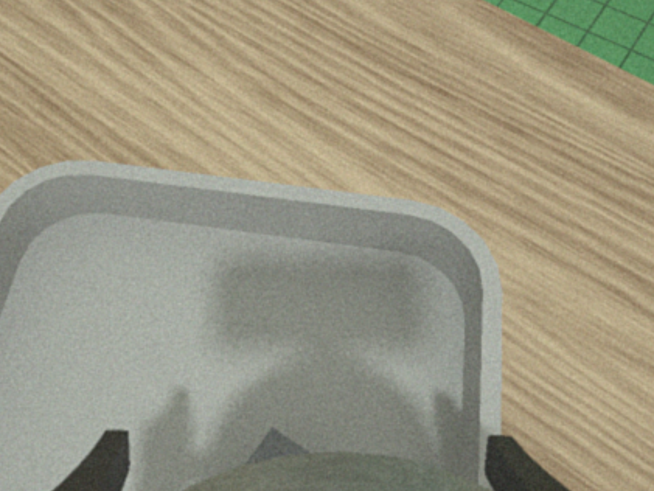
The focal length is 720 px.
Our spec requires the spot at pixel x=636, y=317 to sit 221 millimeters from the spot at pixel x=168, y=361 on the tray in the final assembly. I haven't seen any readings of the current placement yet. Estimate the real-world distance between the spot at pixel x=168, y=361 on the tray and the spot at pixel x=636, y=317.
Roughly 174 millimeters in a straight line.
